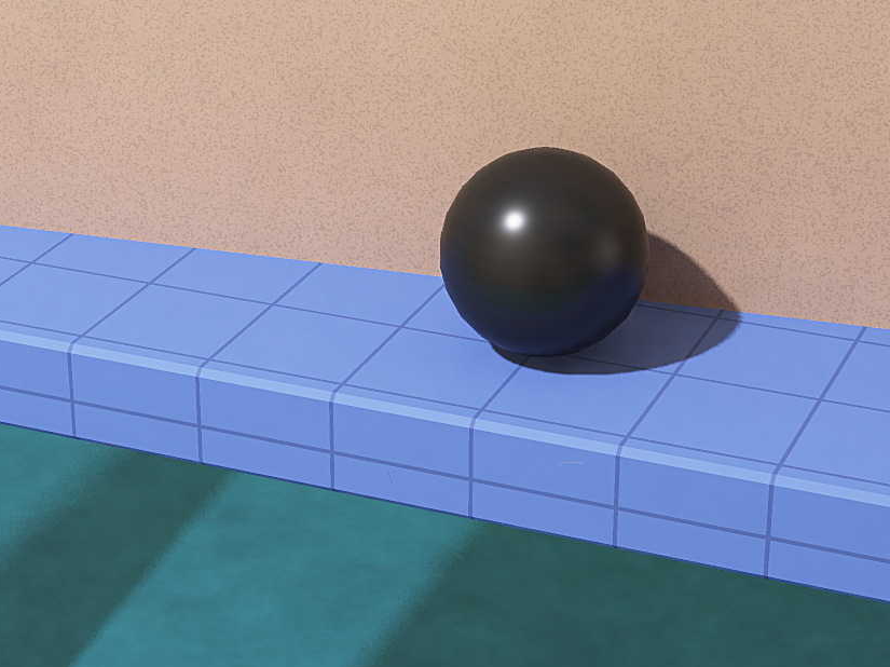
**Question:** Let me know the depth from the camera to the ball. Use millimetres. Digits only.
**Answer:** 641

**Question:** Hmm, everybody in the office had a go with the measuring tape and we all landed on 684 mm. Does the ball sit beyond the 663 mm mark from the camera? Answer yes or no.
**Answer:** yes

